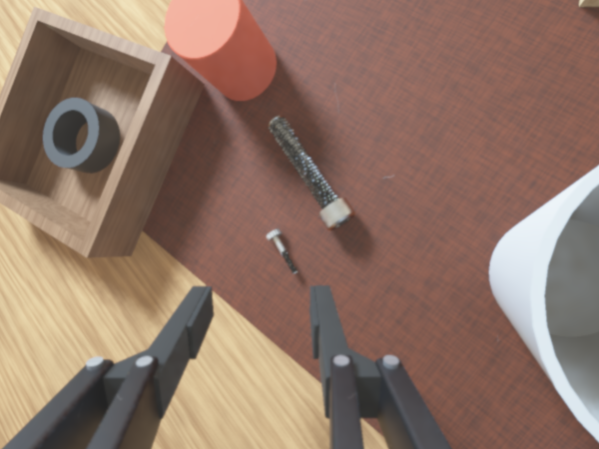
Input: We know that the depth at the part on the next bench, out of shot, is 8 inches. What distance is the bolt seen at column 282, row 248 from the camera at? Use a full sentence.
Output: Seen from the camera, the bolt seen at column 282, row 248 lies at a depth of 8.3 inches.
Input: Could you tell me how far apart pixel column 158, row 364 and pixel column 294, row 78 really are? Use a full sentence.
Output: The straight-line distance between pixel column 158, row 364 and pixel column 294, row 78 is 7.1 inches.
